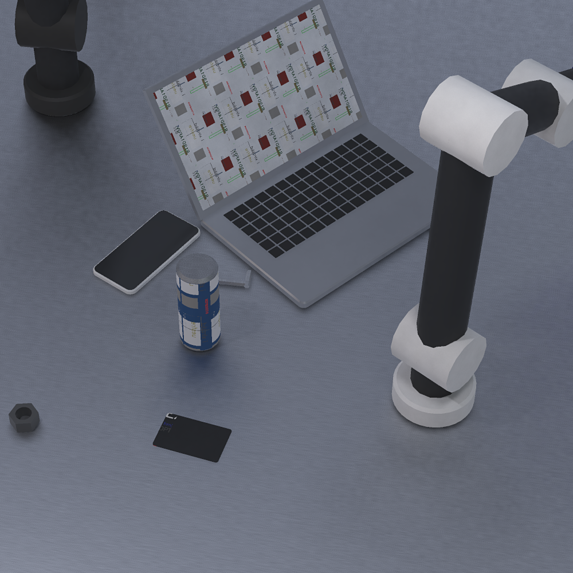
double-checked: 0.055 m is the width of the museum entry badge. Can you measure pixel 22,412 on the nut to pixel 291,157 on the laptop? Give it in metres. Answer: 0.57
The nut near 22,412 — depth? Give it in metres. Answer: 2
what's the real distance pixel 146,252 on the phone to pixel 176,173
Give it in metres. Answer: 0.17
